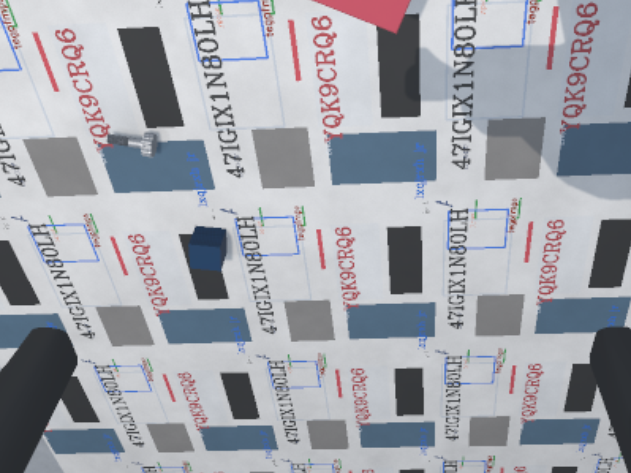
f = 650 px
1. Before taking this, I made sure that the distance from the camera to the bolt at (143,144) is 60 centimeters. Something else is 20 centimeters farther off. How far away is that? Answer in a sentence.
That would be 80 centimeters.
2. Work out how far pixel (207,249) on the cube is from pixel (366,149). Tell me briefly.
Straight line: 18.8 centimeters.
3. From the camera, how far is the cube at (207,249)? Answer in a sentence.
The depth is 65.6 centimeters.
